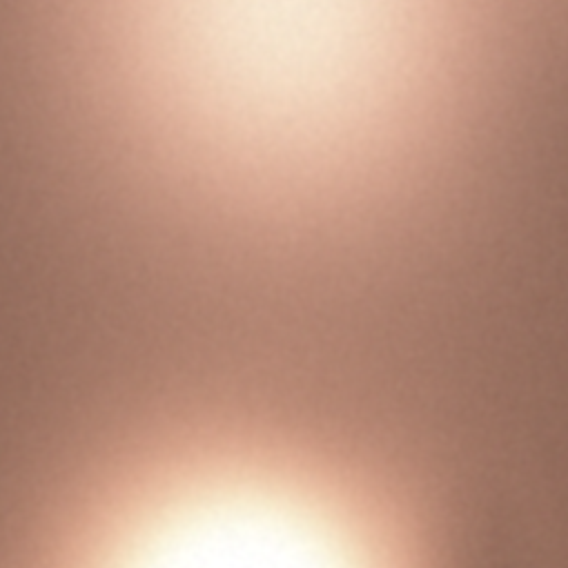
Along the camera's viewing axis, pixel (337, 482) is 11 in out.
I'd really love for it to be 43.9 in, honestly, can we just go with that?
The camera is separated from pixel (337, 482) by 11 in.
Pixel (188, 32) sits 11.8 in from the camera.
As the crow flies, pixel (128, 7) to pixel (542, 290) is 5.3 in.
